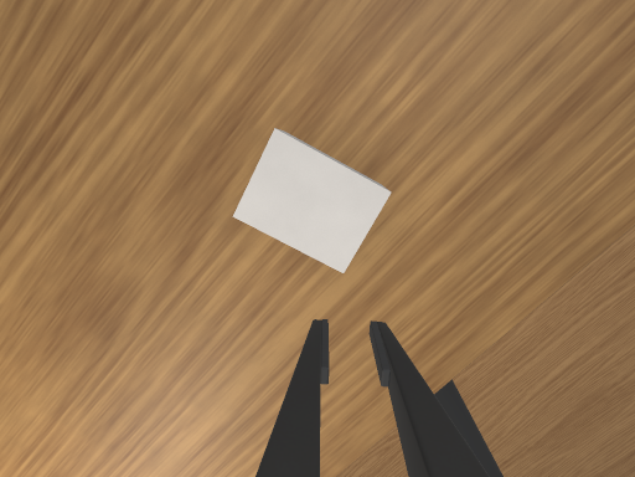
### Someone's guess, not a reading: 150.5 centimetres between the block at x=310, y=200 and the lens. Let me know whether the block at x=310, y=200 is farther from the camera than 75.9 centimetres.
Nope

